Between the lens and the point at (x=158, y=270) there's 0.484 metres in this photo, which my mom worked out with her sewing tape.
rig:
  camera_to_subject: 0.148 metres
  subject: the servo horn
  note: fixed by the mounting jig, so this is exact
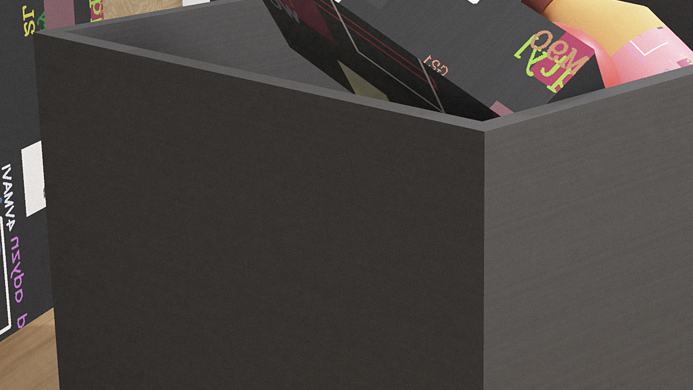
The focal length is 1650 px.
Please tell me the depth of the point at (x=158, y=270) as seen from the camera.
It's 0.484 metres.
